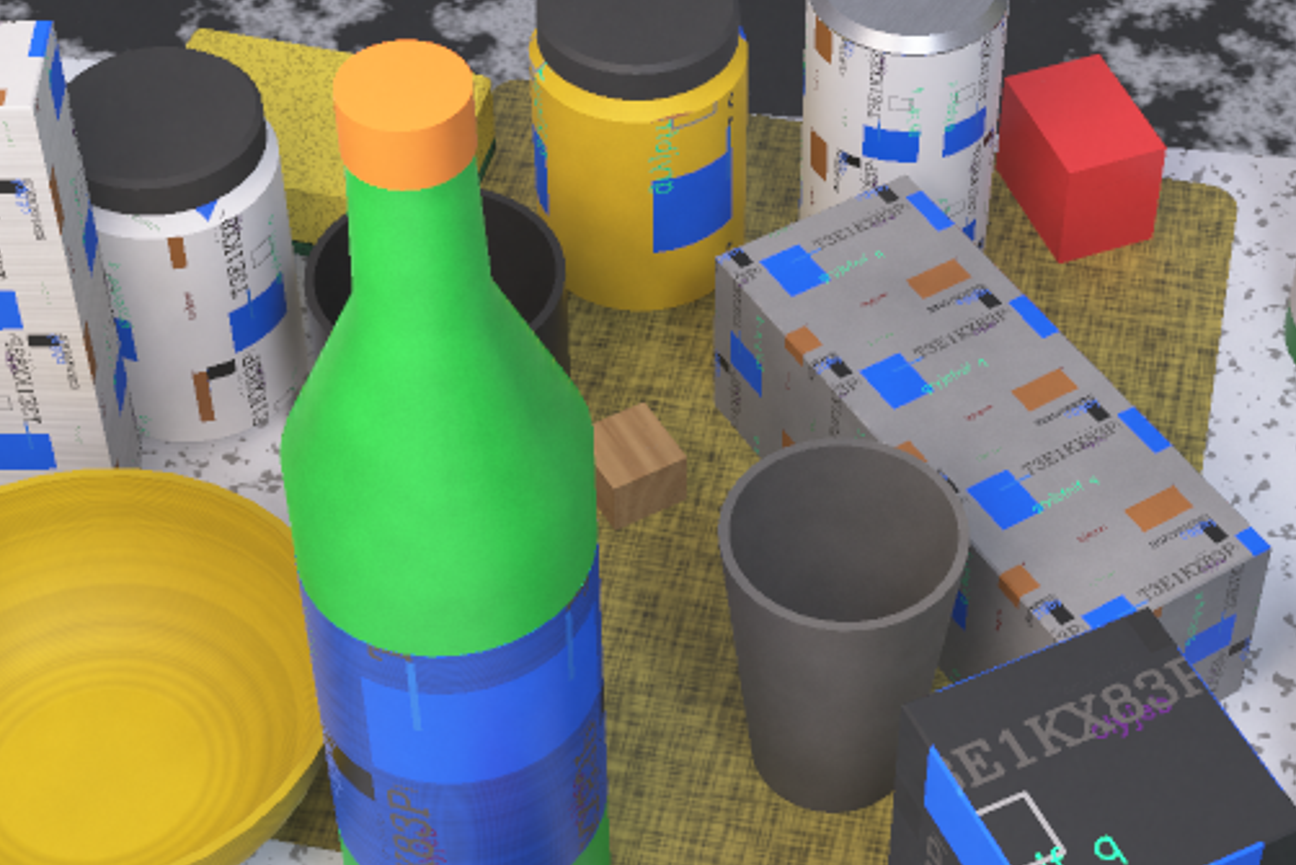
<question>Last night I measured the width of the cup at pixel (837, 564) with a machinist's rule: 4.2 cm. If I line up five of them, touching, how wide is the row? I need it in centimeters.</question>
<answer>21</answer>
